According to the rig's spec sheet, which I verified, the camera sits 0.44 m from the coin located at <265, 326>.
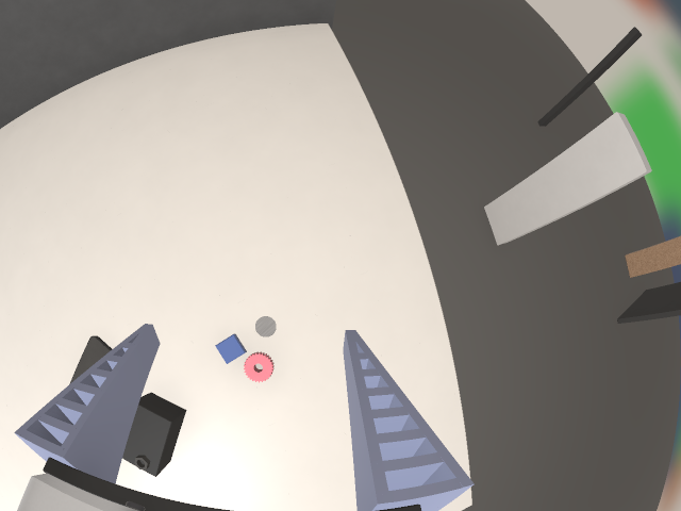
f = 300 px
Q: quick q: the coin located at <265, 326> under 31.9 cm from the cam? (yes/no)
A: No.
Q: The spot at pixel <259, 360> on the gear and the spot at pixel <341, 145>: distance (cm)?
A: 40.3
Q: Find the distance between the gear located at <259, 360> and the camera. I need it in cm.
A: 40.2
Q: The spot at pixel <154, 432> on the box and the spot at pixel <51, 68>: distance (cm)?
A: 86.7
